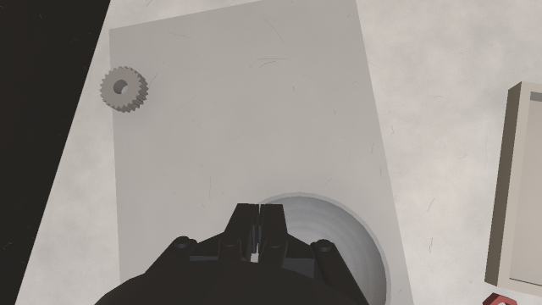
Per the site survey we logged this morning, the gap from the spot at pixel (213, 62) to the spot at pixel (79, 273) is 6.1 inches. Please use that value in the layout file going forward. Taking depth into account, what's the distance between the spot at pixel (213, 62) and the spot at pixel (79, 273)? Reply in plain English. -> The straight-line distance between the spot at pixel (213, 62) and the spot at pixel (79, 273) is 6.1 inches.
